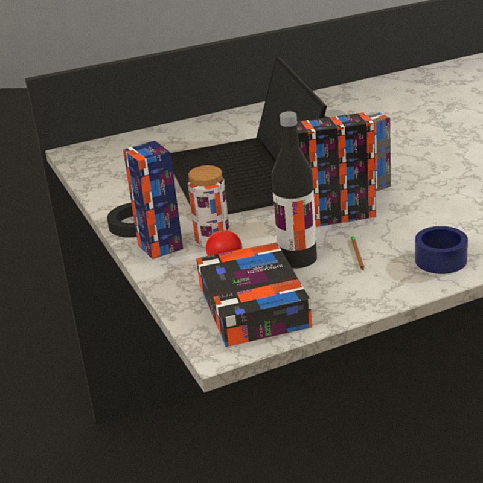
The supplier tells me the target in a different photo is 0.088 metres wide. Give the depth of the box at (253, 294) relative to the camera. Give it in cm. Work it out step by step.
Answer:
Real size ≈ 16.6 cm
Opposite edges: (207, 303), (299, 282)
Size in pixels = √((299 − 207)² + (303 − 282)²) = 94 px
Focal length ≈ 1000 px
Depth = focal length × real size / size in pixels = 1000 × 16.6 / 94 = 176.6 cm
